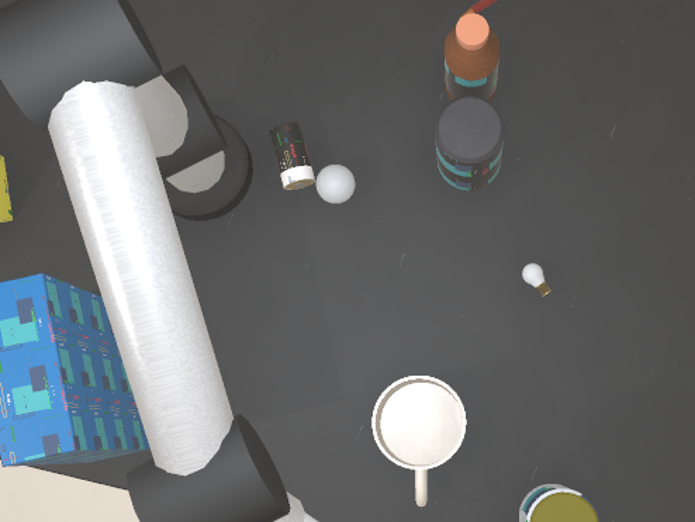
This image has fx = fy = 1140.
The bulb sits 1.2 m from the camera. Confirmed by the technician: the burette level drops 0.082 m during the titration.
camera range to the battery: 1.197 m
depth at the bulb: 1.2 m
